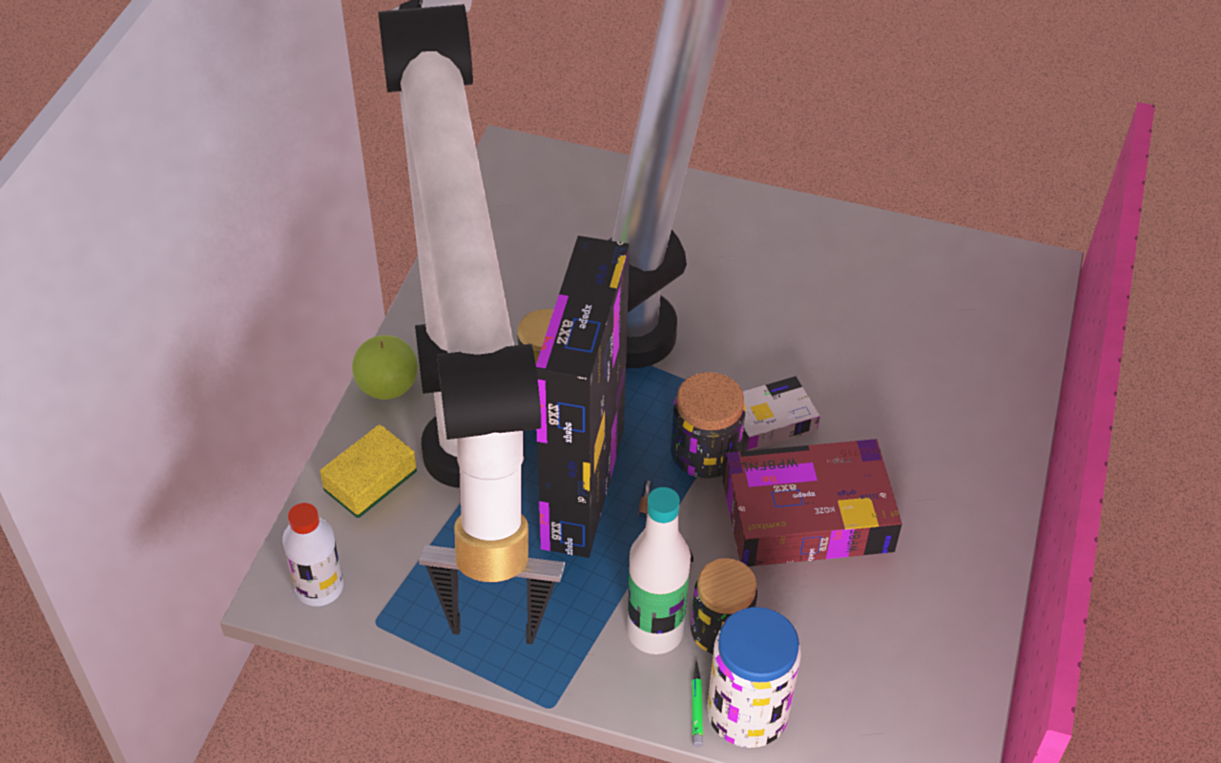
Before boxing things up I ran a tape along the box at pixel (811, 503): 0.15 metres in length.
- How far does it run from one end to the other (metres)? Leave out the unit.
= 0.15
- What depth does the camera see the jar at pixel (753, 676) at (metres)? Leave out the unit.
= 1.26
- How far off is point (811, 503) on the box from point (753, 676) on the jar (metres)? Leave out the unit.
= 0.24
